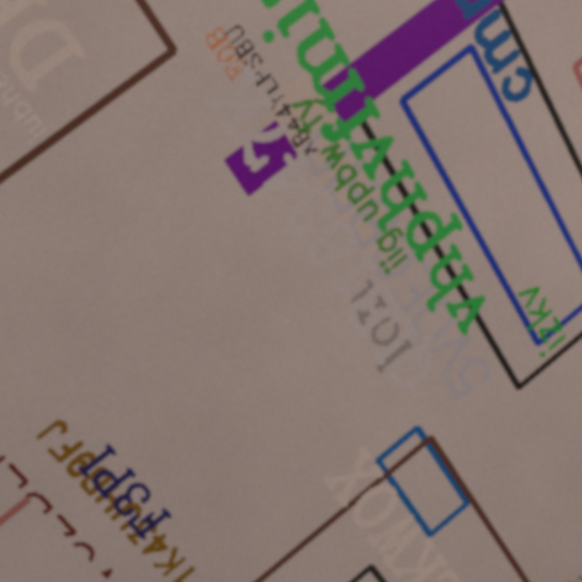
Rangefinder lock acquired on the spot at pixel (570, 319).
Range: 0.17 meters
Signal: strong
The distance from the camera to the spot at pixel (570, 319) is 0.17 meters.
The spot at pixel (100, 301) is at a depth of 0.13 meters.
